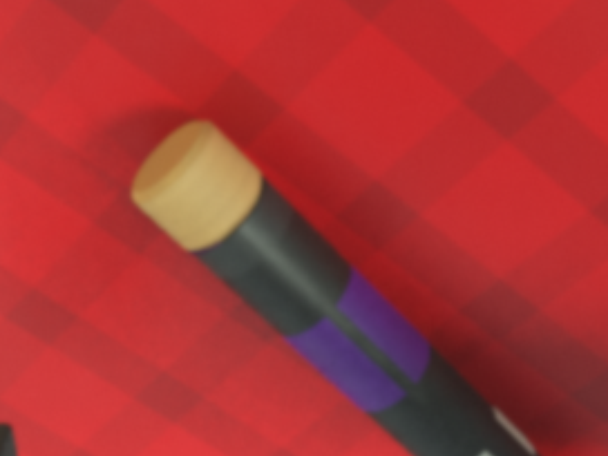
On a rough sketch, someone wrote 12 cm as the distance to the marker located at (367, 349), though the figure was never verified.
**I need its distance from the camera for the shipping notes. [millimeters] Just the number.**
146

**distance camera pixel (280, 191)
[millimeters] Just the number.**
148

